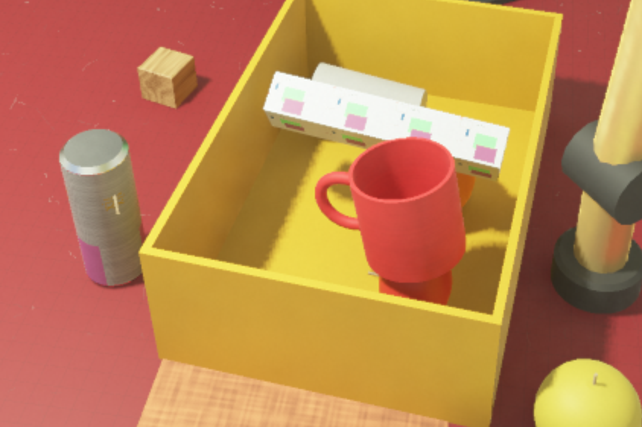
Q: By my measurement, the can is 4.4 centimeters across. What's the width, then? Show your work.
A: Actual size ≈ 4.4 cm (from the question)
There's nothing to calculate: the width is 4.4 cm.
